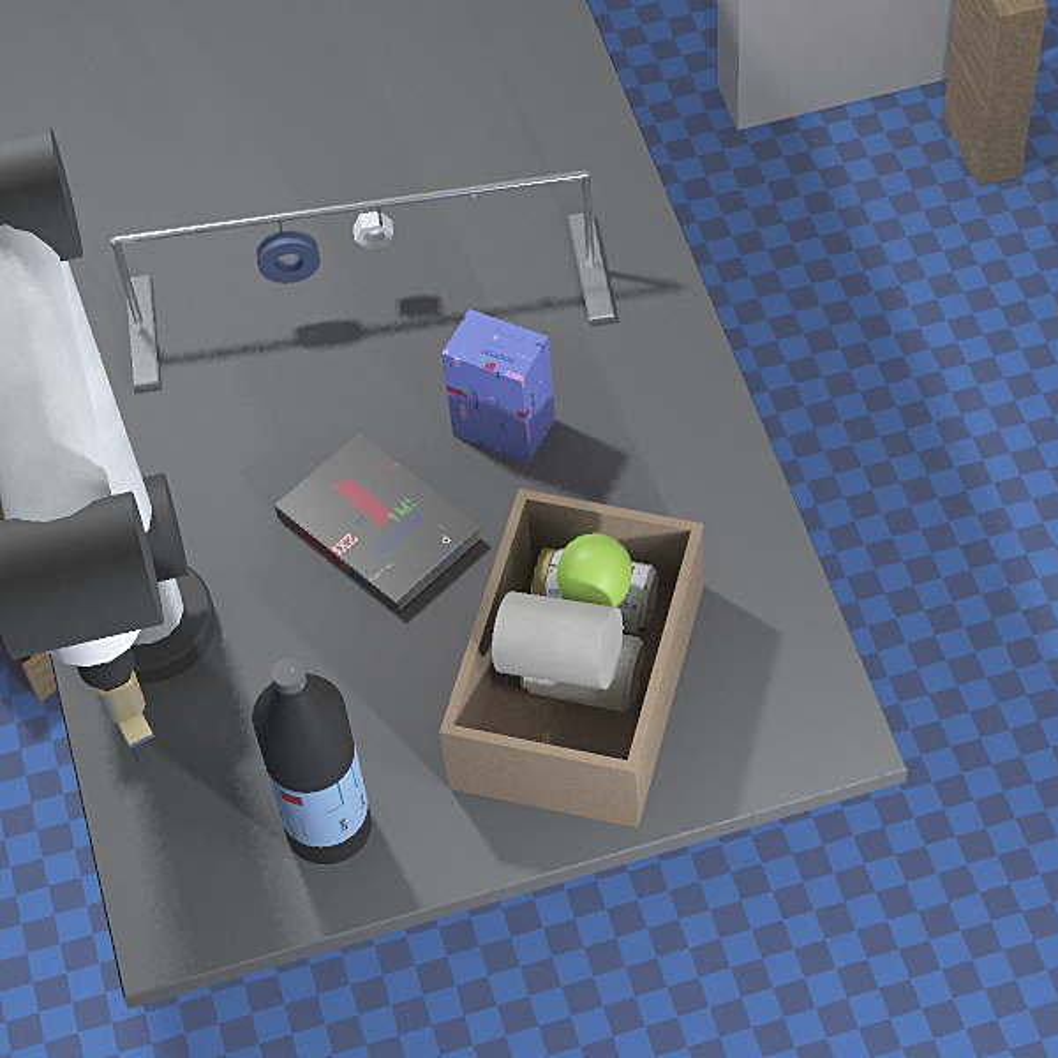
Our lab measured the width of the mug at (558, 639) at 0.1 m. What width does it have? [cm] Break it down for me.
True size = 10.0 cm (as stated)
So the width is 10.0 cm.
